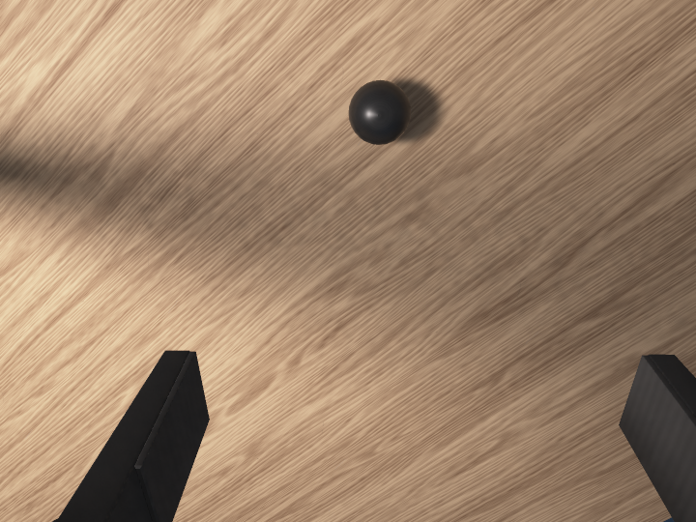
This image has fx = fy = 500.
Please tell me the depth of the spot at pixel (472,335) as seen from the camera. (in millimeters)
425
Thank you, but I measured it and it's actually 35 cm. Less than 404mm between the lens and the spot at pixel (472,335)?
yes
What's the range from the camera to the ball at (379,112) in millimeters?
268
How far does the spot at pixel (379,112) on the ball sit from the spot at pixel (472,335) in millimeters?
170
